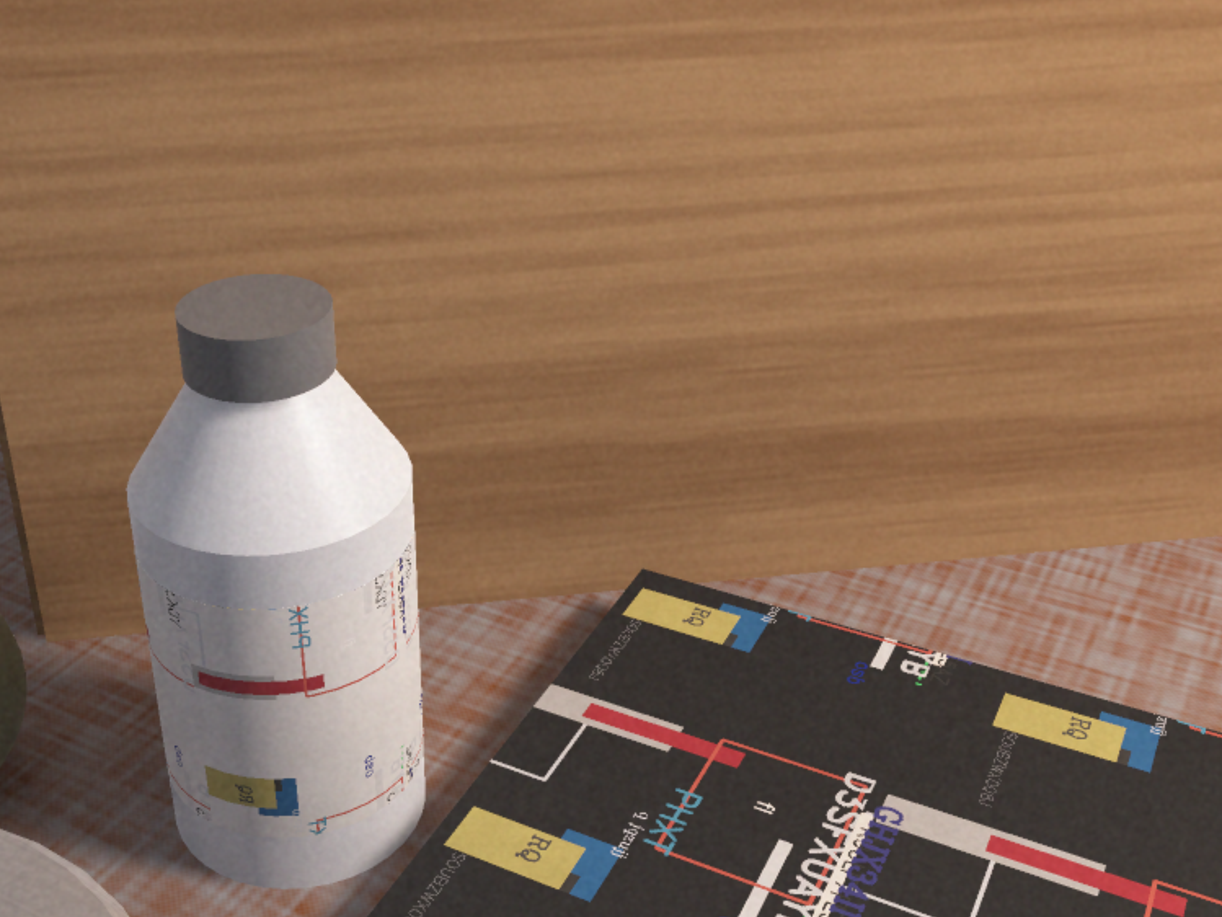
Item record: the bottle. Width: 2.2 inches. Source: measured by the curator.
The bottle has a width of 2.2 inches.
